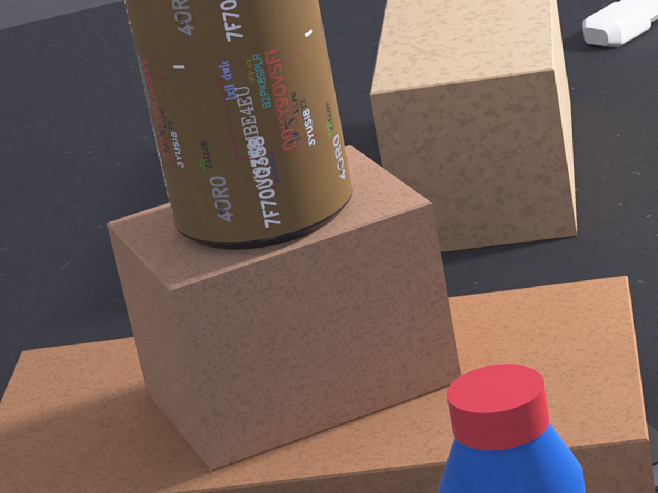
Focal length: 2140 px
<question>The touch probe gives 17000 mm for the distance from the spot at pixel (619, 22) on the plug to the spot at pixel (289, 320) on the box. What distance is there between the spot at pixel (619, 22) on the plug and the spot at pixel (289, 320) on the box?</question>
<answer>17000 mm can't be right. It looks like about 513 mm.</answer>
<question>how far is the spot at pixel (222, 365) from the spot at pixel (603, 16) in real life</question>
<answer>539 mm</answer>
